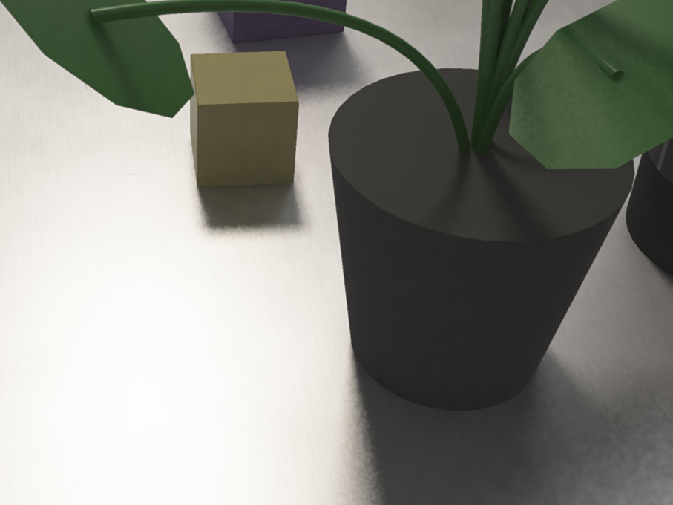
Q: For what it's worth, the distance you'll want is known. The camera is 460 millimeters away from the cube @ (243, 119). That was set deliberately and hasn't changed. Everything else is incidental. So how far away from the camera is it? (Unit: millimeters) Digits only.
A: 460
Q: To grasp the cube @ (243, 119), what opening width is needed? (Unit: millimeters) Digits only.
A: 42
